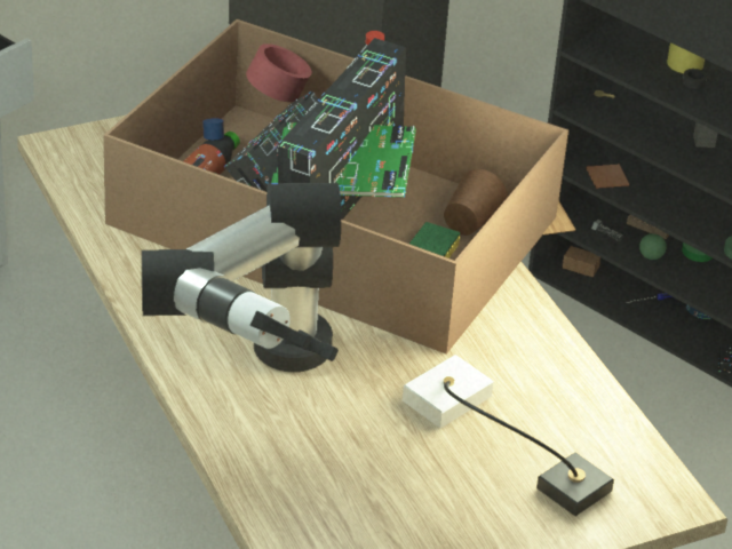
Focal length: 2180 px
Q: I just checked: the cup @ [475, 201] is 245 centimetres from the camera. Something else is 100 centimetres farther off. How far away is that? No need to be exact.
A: 345 centimetres
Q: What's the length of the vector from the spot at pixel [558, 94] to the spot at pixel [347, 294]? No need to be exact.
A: 107 centimetres
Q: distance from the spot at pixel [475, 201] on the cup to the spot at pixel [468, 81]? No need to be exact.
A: 154 centimetres
